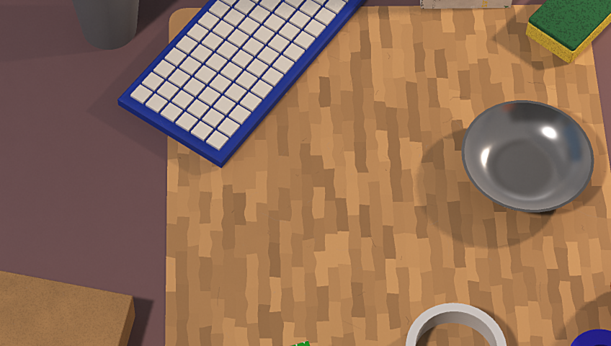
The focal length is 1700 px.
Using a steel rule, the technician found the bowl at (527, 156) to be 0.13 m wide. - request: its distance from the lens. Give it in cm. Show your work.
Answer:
Physical size ≈ 13.0 cm (from the question)
Opposite edges: (463, 137), (591, 175)
Size in the image = √((591 − 463)² + (175 − 137)²) = 134 px
Depth = focal length × physical size / size in the image = 1700 × 13.0 / 134 = 164.9 cm
